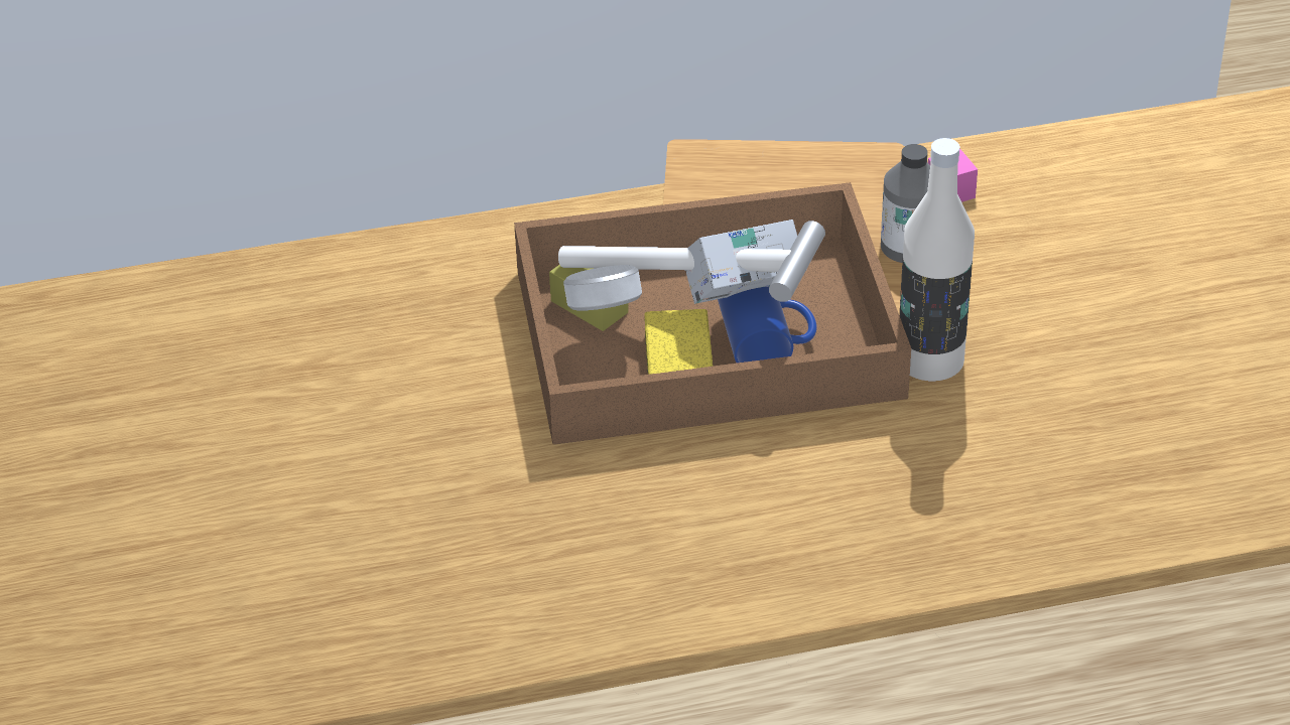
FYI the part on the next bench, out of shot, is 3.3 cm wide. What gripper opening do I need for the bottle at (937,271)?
7 cm.

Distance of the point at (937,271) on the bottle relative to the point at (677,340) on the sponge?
31 cm.

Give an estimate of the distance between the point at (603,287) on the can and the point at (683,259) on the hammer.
10 cm.

